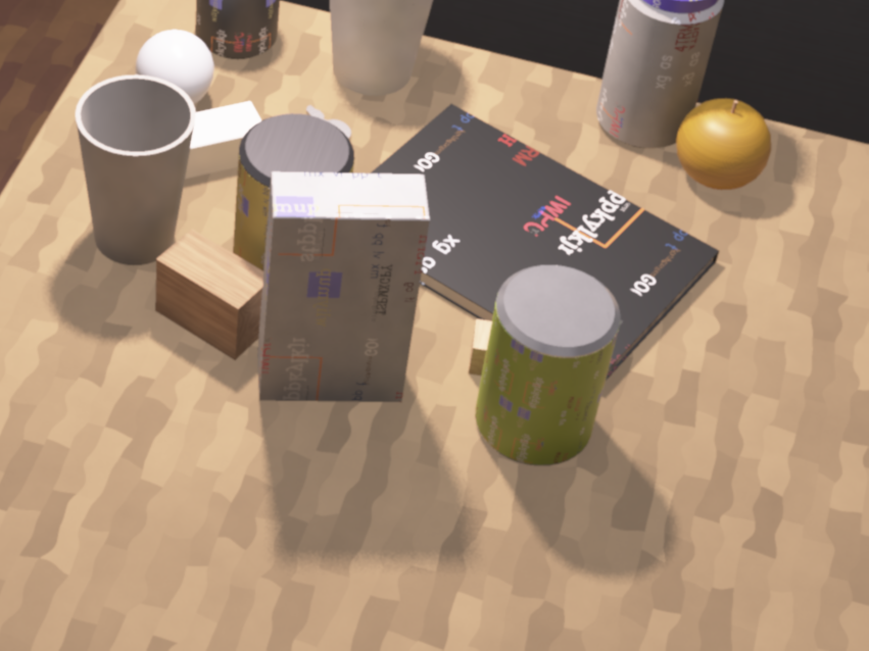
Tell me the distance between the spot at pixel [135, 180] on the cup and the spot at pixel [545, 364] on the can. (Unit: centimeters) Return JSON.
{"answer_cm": 29}

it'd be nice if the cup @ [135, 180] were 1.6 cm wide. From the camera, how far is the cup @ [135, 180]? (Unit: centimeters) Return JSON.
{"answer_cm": 130.3}

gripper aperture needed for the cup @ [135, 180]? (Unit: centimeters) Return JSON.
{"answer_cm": 6.6}

